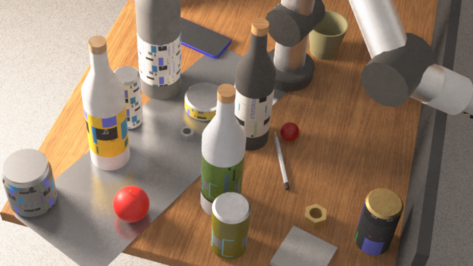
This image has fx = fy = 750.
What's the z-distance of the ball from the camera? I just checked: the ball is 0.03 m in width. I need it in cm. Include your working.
Physical size ≈ 3.0 cm (your figure)
Endpoints: (280, 132), (299, 132)
Size in the image = 299 − 280 = 19 px
Depth = focal length × physical size / size in the image = 750 × 3.0 / 19 = 118.4 cm
